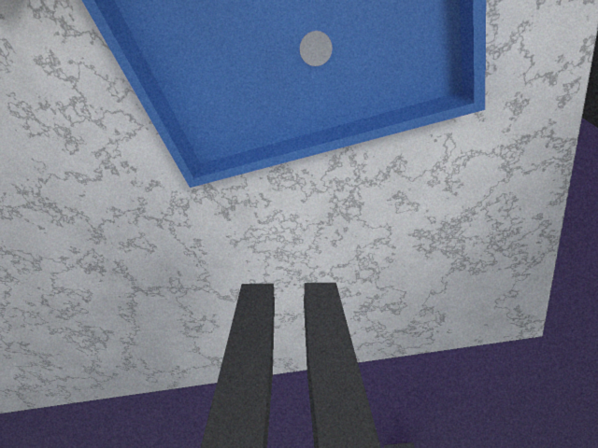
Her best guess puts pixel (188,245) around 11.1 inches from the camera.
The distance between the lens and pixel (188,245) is 14.6 inches.
